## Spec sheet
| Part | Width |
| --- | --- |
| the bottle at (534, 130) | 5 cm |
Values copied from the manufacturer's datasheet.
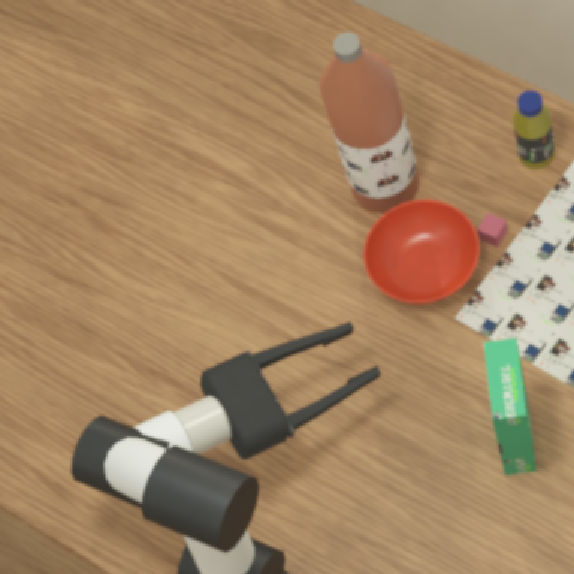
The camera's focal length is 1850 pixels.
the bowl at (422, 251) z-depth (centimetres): 251
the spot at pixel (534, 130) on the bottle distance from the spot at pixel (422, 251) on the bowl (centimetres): 22
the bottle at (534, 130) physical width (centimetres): 5
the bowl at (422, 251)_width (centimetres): 16
